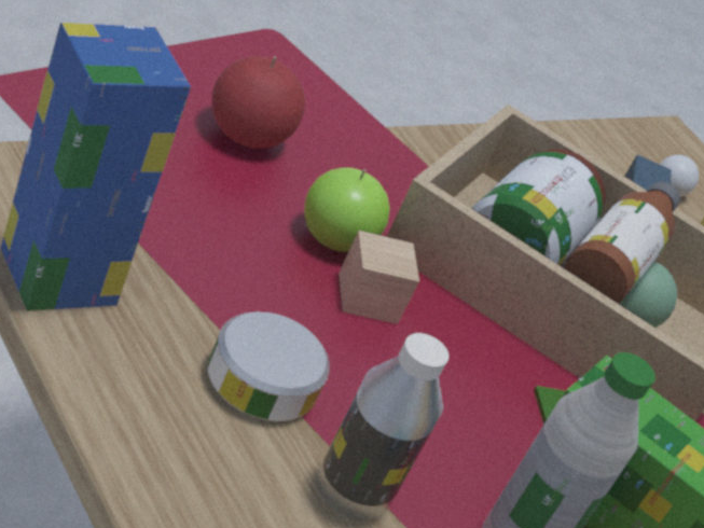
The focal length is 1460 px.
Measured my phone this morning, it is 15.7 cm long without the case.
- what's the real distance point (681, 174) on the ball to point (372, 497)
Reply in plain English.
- The straight-line distance between point (681, 174) on the ball and point (372, 497) is 63.2 cm.
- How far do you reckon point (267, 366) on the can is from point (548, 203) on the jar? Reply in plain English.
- A string stretched from point (267, 366) on the can to point (548, 203) on the jar would measure 32.1 cm.
